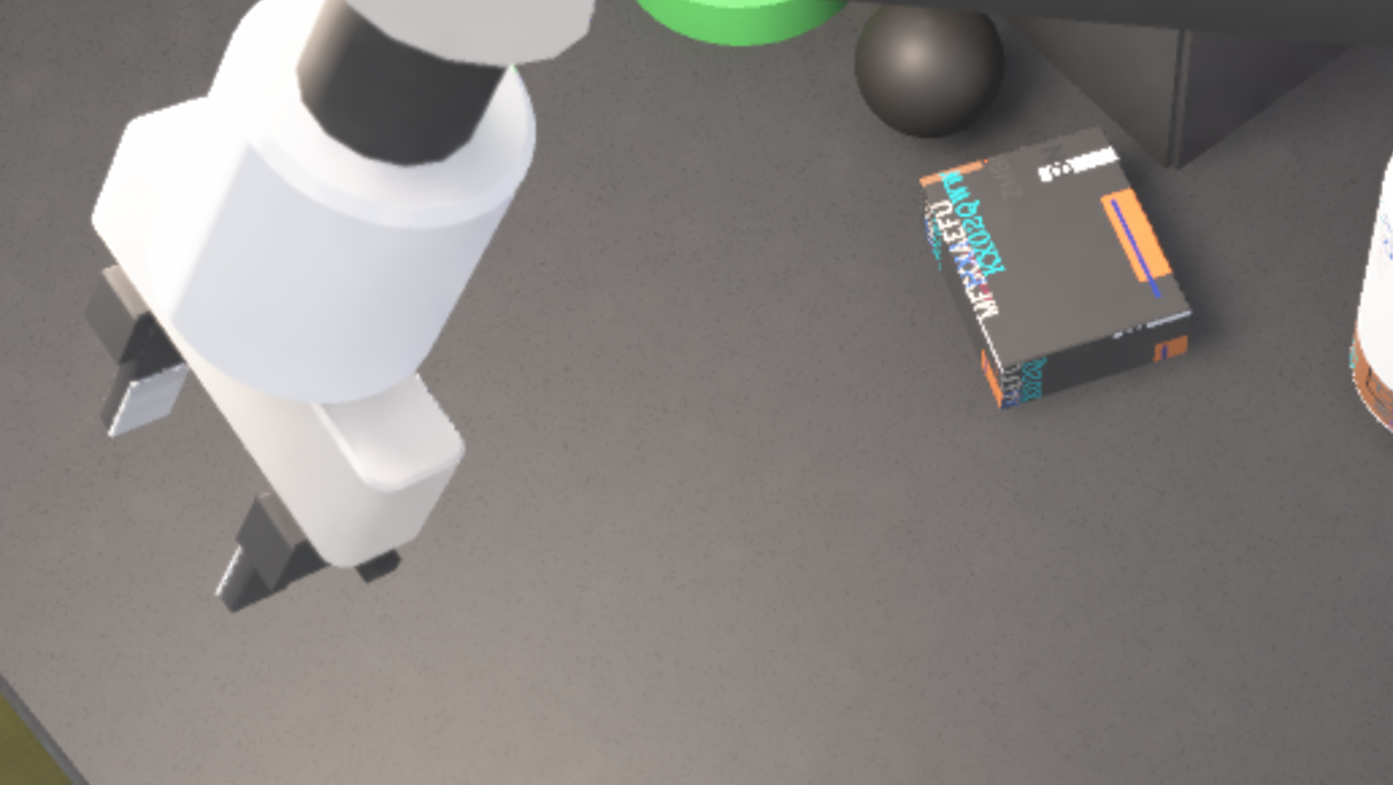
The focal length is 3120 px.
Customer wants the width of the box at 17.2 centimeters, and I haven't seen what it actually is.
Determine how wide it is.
roughly 7.5 centimeters
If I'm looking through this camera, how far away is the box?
The depth is 112.2 centimeters.
